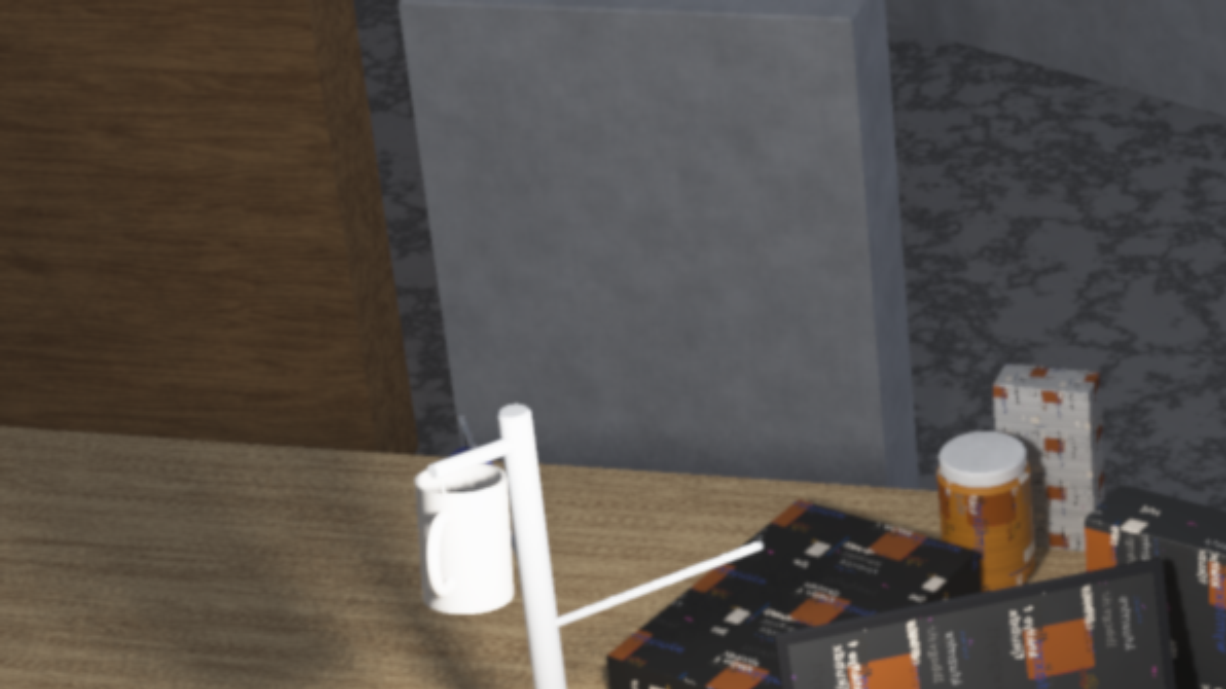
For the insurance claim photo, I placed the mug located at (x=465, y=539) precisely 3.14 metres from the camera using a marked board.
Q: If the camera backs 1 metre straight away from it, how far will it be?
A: 4.14 metres
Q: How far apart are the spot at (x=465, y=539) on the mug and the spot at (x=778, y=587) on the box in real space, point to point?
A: ~0.52 metres
